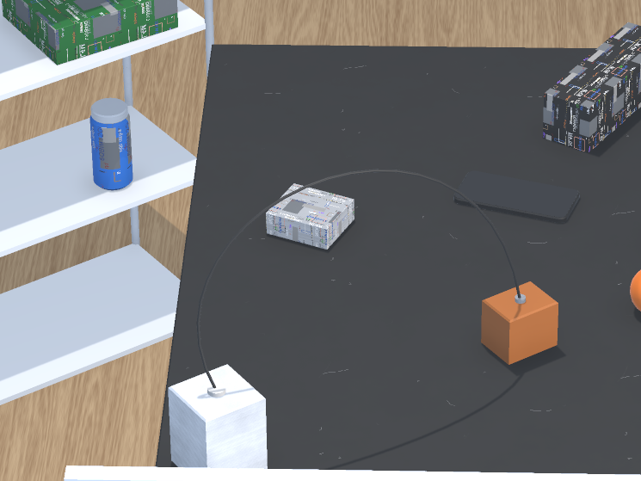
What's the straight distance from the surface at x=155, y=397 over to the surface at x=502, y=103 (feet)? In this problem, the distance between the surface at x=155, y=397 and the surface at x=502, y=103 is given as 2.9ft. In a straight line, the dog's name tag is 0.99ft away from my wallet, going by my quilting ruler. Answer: 2.9
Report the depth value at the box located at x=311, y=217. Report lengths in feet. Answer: 11.3
